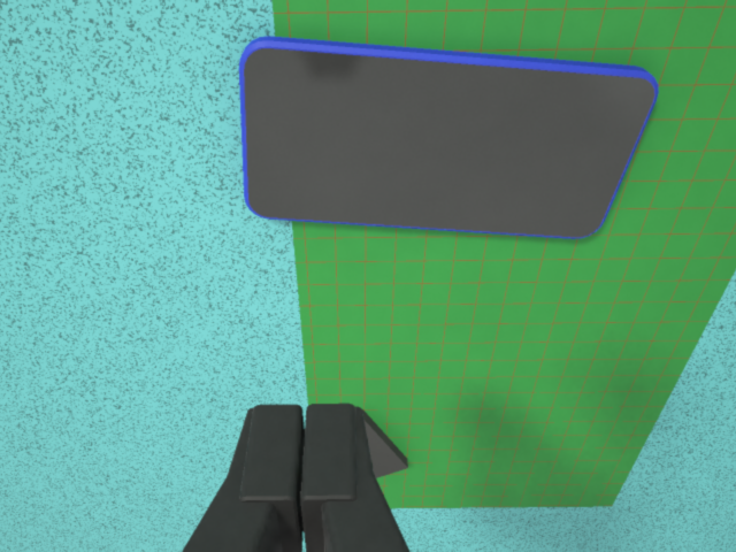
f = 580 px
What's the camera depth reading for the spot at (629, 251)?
10.5 inches
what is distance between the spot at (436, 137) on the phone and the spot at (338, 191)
1.7 inches
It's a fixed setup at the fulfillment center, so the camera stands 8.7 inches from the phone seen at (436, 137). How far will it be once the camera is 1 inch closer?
7.7 inches
